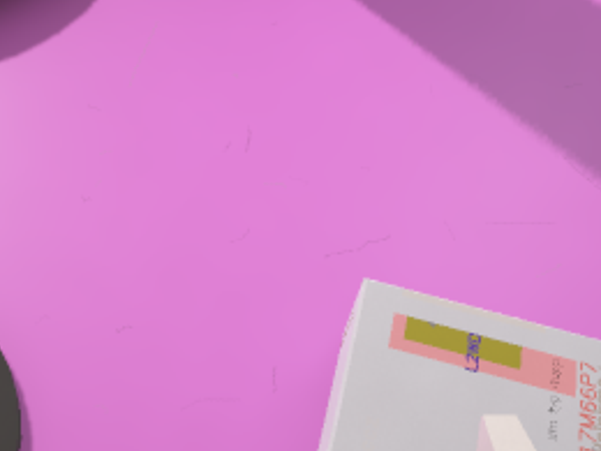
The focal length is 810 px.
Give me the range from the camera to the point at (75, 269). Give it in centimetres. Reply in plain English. Roughly 21.4 centimetres.
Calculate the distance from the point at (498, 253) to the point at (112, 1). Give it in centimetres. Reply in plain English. Looks like 15.2 centimetres.
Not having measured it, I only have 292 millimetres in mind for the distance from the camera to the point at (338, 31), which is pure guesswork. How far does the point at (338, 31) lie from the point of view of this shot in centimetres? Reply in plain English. Around 27.5 centimetres.
